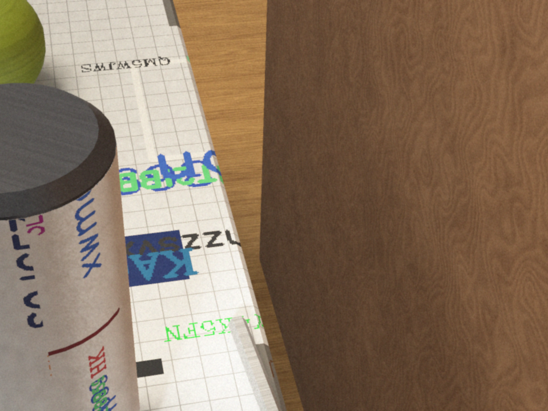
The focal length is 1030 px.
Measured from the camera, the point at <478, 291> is 58.1 cm away.
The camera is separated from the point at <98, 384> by 29.3 cm.
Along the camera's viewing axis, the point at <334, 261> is 91.8 cm out.
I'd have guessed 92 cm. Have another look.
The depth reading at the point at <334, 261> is 91.8 cm.
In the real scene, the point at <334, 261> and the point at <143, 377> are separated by 55.5 cm, point to point.
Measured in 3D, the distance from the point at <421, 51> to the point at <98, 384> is 39 cm.
